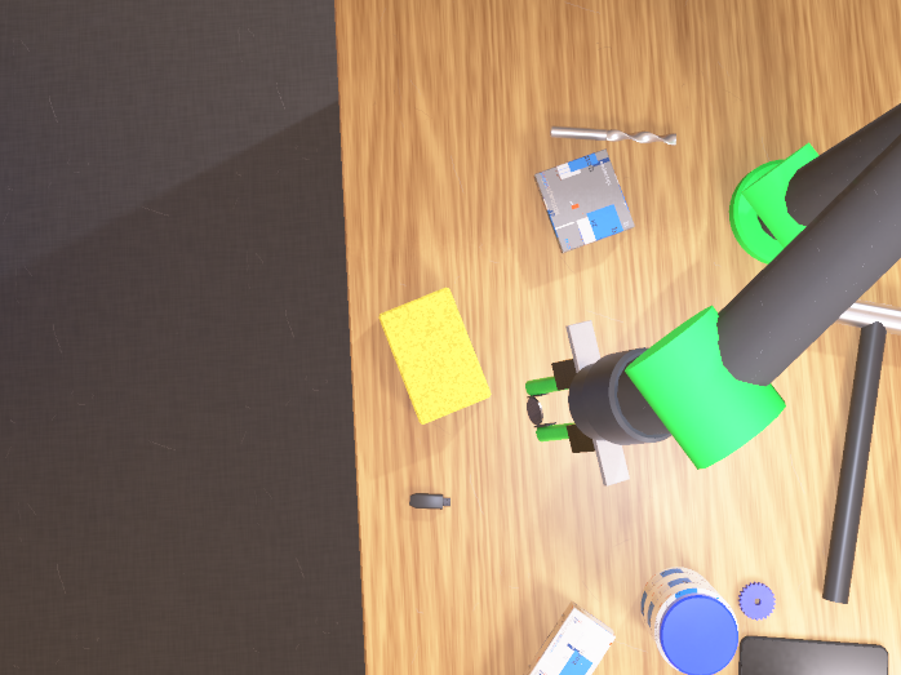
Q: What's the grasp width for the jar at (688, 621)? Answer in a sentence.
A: I'd say 0.07m.
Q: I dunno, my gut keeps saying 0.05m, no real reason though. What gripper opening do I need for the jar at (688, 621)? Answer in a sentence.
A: It's about 0.07m across.
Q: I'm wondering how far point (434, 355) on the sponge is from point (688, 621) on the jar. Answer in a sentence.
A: I'd say 0.34m.
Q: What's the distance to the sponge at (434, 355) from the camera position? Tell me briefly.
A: Close to 1.38m.
